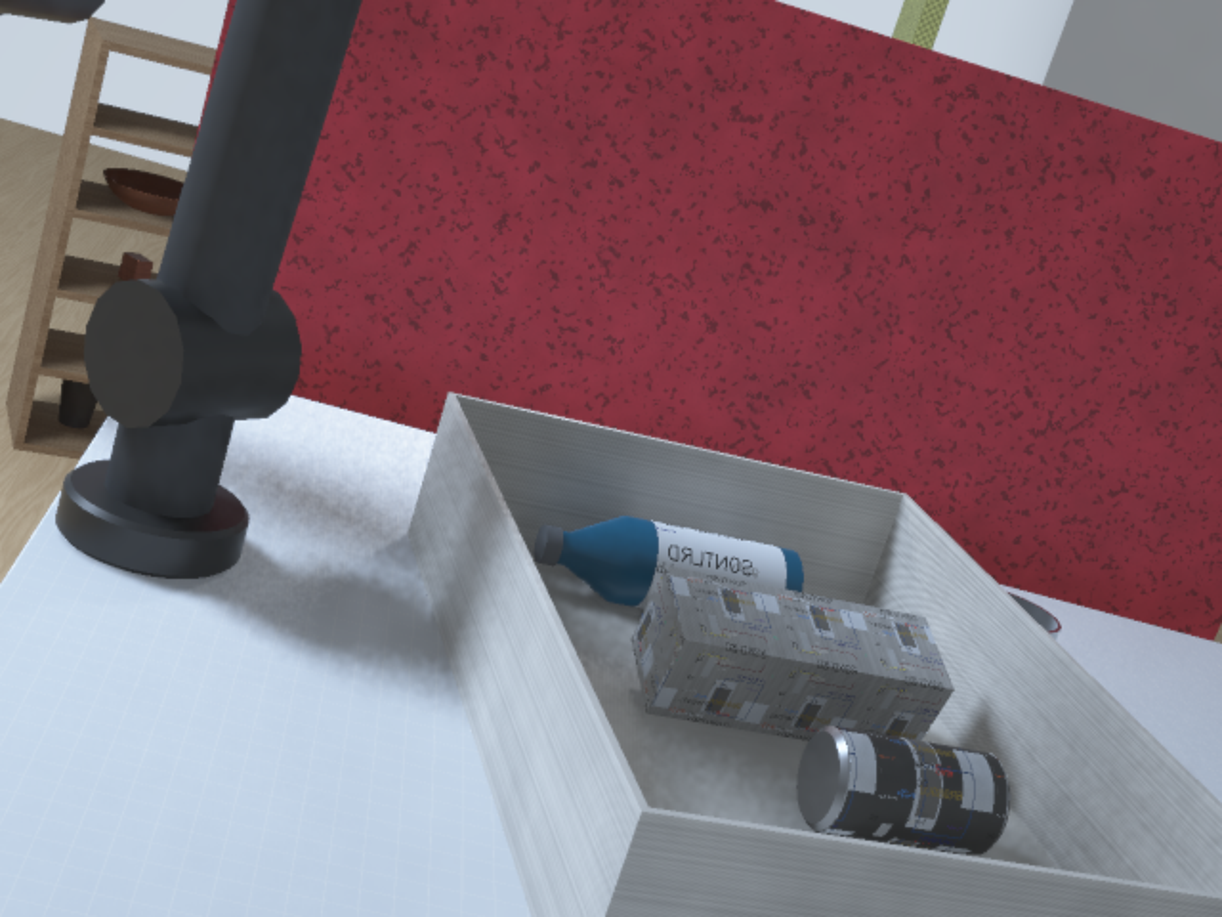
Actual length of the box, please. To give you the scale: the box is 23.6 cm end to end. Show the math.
Physical size = 23.6 cm (as stated)
No estimate is needed, so the answer is 23.6 cm.
